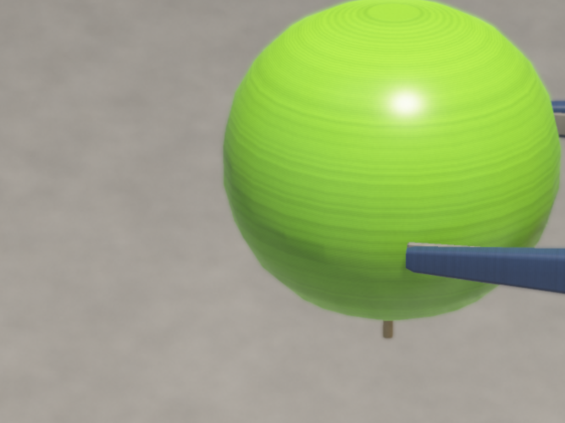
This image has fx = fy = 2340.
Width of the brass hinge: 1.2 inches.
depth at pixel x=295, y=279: 20 inches
